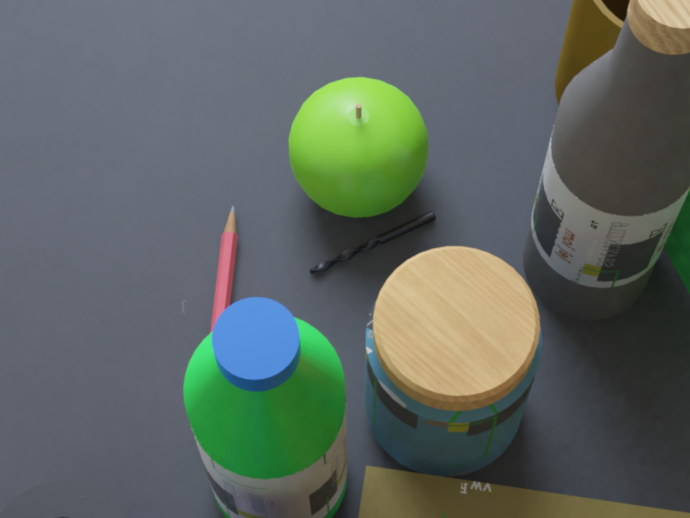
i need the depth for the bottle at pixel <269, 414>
54.8cm
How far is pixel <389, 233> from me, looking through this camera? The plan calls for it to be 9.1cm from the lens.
73.1cm
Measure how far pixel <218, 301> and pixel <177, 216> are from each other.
5.2cm
